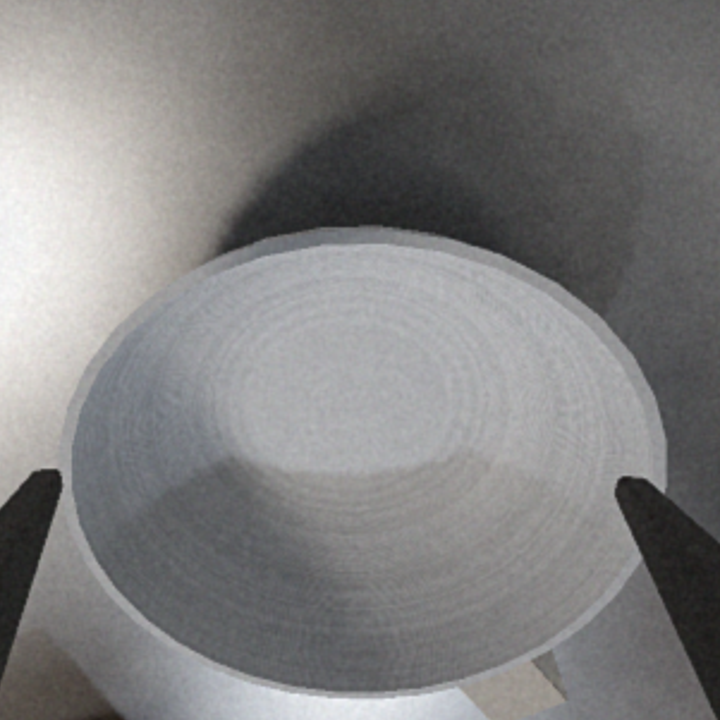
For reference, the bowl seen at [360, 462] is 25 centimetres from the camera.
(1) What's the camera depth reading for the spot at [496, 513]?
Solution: about 24.9 centimetres
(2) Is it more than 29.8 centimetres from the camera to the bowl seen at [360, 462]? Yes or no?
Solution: no
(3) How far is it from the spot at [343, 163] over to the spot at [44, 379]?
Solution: about 12.5 centimetres
